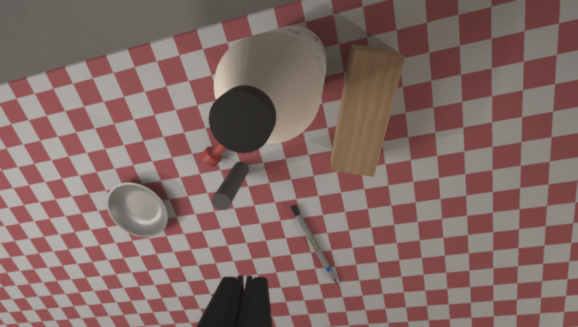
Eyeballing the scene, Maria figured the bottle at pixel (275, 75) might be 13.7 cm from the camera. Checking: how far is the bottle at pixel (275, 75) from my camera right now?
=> Maybe 17.6 cm.
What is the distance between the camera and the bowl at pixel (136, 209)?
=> 45 cm or so.
